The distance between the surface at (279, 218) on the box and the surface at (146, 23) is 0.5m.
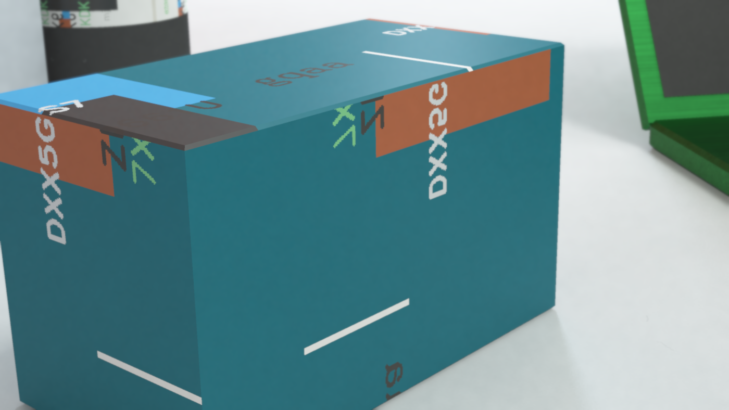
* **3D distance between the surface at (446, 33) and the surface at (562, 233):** 0.14m
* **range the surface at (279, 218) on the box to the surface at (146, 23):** 0.5m
